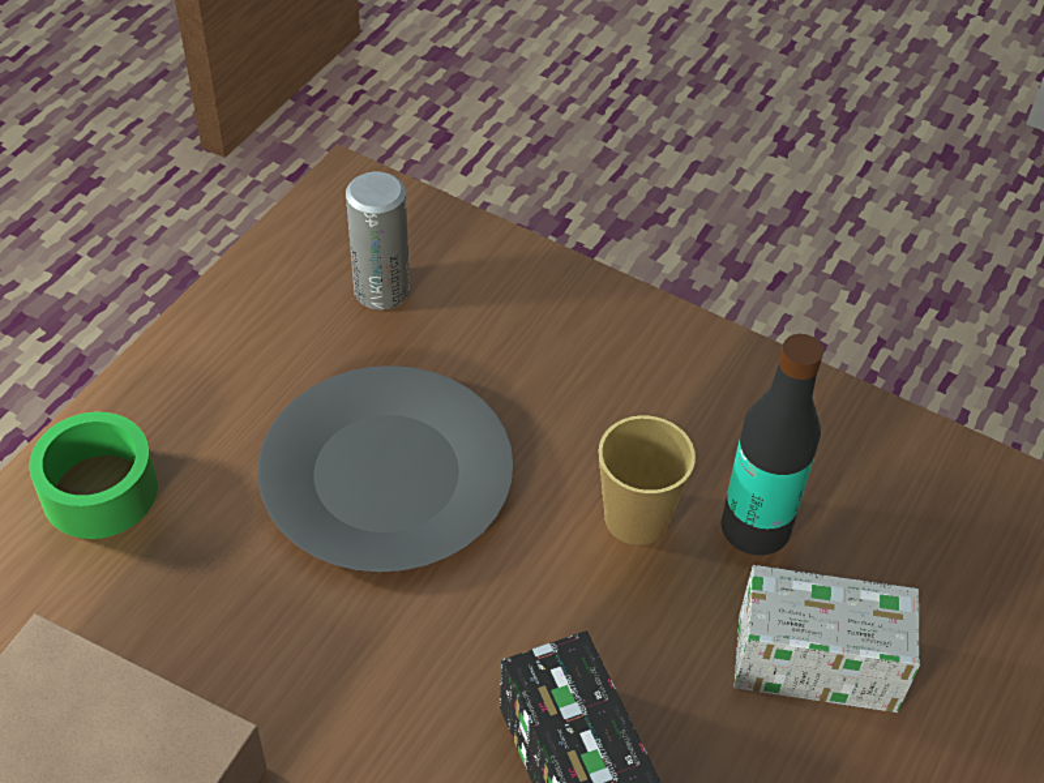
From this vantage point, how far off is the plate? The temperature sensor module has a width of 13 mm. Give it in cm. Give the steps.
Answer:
Real size ≈ 21.6 cm
Opposite edges: (259, 468), (512, 468)
Size in pixels = 512 − 259 = 253 px
Focal length ≈ 1520 px
Distance from the camera = focal length × real size ÷ size in pixels = 1520 × 21.6 ÷ 253 = 129.8 cm
